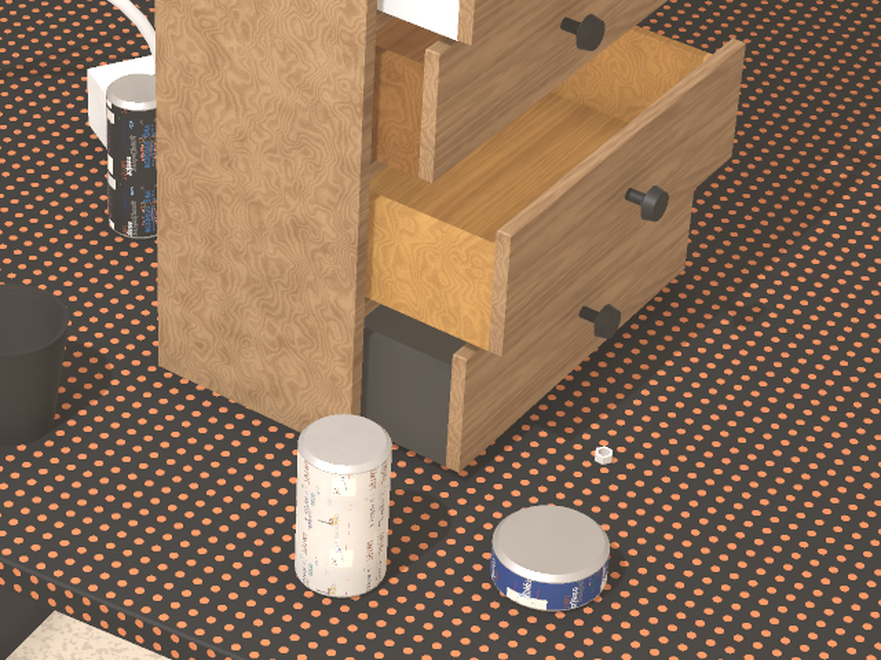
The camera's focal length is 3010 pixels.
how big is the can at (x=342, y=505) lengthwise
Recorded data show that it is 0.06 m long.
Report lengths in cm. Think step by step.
Real size = 6.0 cm (given)
There's nothing to calculate: the length is 6.0 cm.
